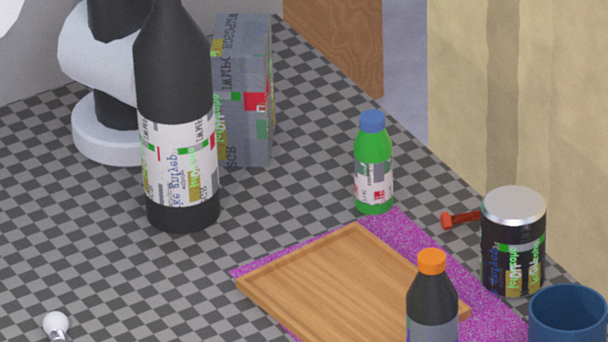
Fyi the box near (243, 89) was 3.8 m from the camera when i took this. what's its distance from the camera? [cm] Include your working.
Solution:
Depth = 380.0 cm (as stated)
Answer: 380.0 cm
